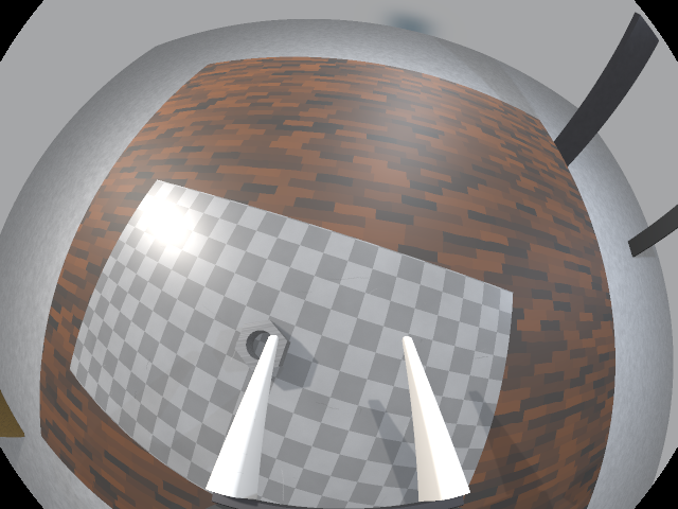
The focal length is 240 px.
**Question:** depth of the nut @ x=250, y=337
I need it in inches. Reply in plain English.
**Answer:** The camera sees the nut @ x=250, y=337 at a depth of 7.2 inches.

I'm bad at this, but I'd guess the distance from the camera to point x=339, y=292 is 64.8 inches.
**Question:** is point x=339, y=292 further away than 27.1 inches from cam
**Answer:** No

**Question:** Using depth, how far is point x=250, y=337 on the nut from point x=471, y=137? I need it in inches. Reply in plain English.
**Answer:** Going straight from point x=250, y=337 on the nut to point x=471, y=137 covers 16.9 inches.

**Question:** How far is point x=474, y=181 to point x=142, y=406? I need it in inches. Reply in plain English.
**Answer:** Between point x=474, y=181 and point x=142, y=406, the distance is 19 inches.

